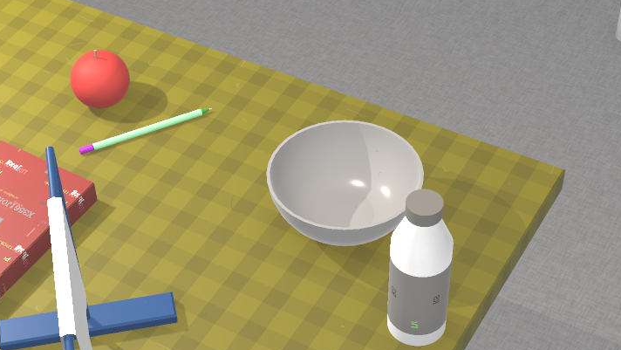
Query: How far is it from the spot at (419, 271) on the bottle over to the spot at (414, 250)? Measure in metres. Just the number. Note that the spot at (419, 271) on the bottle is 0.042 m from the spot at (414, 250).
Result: 0.042
